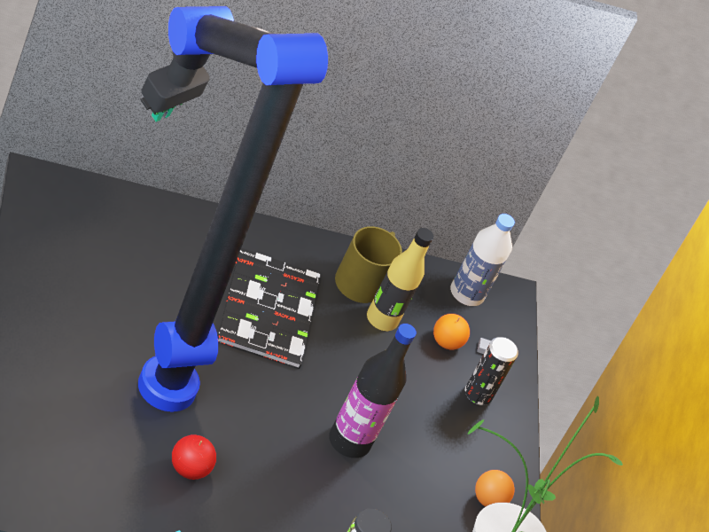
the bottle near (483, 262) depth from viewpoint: 4.92 m.
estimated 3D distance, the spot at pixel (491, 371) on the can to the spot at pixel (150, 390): 0.61 m.
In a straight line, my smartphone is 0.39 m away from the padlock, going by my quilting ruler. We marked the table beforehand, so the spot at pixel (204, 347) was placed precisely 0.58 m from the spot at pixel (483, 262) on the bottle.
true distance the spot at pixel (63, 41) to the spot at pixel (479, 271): 0.79 m.
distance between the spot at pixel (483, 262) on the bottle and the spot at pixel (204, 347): 0.58 m.
